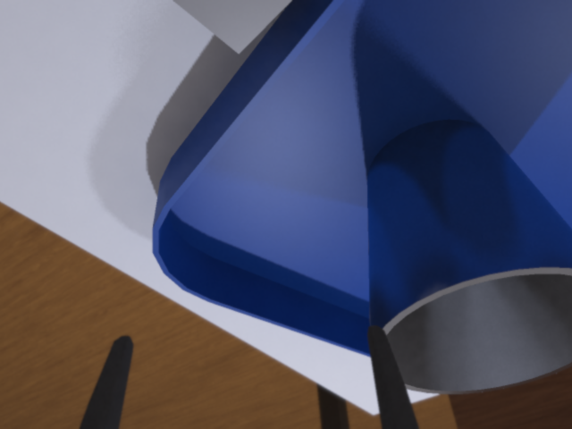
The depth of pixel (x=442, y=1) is 177 millimetres.
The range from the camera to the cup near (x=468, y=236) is 161 millimetres.
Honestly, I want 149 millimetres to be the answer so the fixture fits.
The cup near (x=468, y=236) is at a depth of 161 millimetres.
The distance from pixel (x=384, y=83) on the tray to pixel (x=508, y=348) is 120 millimetres.
